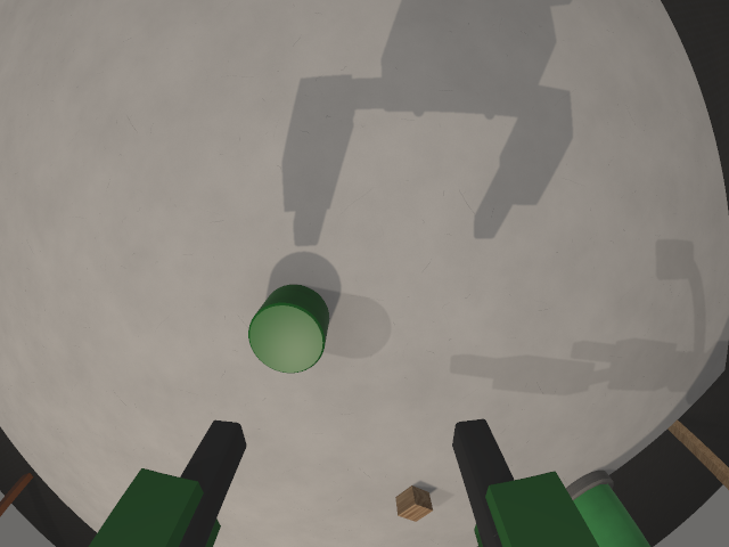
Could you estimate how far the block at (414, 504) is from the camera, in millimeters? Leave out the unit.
257
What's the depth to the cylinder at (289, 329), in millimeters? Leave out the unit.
190
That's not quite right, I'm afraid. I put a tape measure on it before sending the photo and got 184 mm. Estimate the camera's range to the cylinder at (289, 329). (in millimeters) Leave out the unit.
184
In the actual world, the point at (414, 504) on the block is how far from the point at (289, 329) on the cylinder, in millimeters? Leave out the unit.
208
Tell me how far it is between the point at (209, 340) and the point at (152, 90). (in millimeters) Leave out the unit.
189
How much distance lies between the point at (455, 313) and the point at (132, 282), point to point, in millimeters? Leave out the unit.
243
